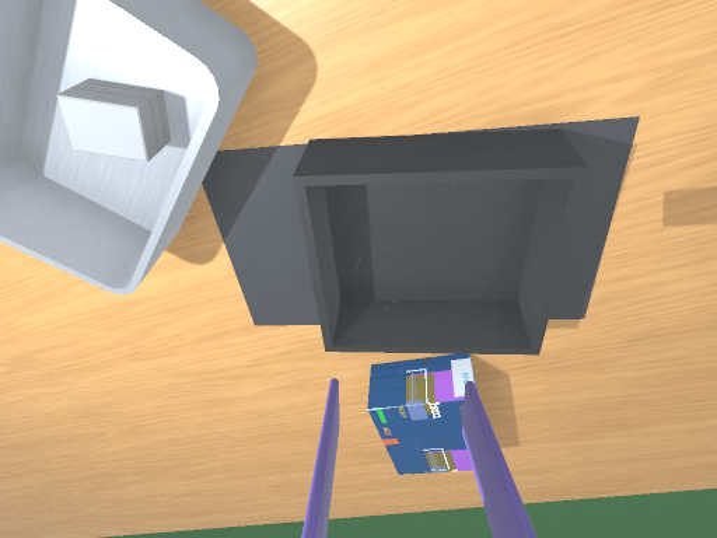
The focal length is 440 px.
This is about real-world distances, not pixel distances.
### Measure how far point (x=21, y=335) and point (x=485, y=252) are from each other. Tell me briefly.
The distance is about 0.584 m.

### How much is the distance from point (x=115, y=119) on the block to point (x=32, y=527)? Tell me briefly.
Somewhere around 1.123 m.

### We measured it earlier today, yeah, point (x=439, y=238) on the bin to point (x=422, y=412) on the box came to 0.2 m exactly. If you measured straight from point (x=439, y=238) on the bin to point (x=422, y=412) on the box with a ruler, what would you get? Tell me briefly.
From what you told me, 0.2 m.

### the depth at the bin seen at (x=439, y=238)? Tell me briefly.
It's 0.413 m away.

